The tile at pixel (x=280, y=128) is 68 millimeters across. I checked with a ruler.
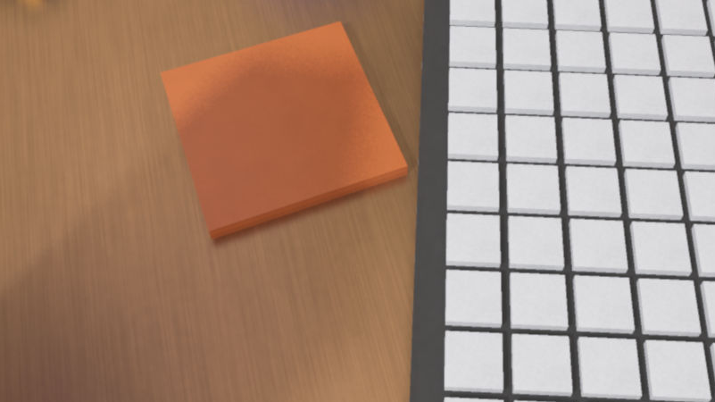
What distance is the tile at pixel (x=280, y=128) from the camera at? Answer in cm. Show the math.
True size = 6.8 cm (from the question)
Edges: (185, 156), (373, 94)
Apparent size = √((373 − 185)² + (156 − 94)²) = 198 px
Focal length ≈ 920 px
Distance from the camera = focal length × true size ÷ apparent size = 920 × 6.8 ÷ 198 = 31.6 cm
